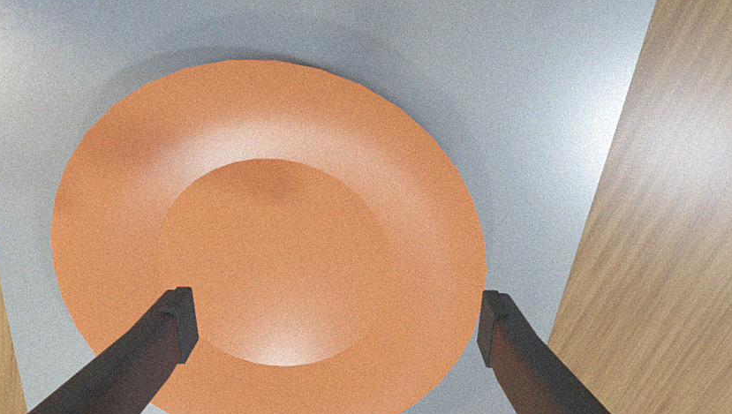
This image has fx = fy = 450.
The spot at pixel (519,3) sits 21.9 centimeters from the camera.
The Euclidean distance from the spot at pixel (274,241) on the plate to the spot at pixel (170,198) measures 6.2 centimeters.
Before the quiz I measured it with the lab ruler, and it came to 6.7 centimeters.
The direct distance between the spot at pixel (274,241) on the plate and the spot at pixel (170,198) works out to 6.7 centimeters.
